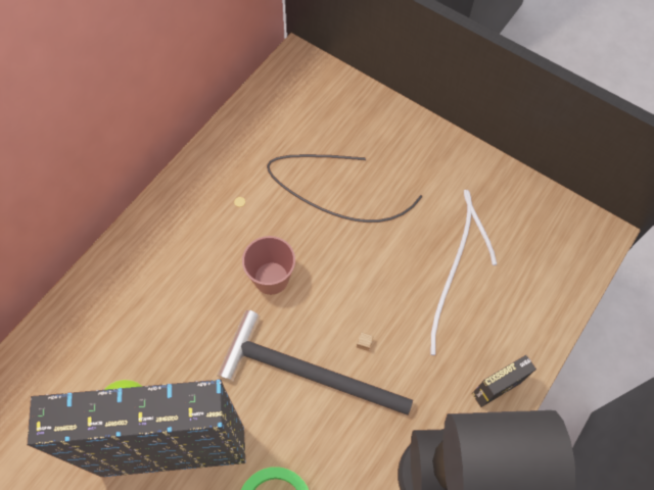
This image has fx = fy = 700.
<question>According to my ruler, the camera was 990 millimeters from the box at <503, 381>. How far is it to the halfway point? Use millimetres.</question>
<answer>495</answer>
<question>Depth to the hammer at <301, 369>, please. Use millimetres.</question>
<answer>1057</answer>
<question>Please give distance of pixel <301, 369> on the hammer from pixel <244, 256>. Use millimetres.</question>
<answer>192</answer>
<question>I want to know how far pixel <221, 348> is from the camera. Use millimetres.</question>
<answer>1094</answer>
